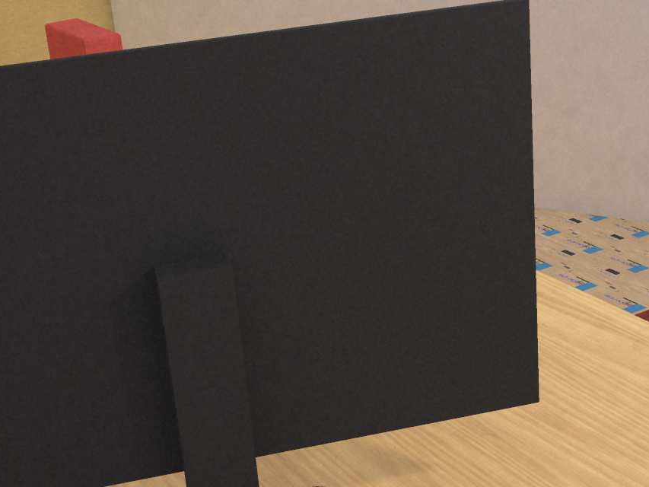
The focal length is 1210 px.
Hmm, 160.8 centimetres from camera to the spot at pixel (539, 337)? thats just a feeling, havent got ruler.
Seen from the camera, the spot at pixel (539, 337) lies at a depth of 136.1 centimetres.
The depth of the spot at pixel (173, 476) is 115.3 centimetres.
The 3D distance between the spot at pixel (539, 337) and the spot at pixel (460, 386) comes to 38.8 centimetres.
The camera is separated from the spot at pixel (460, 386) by 99.6 centimetres.
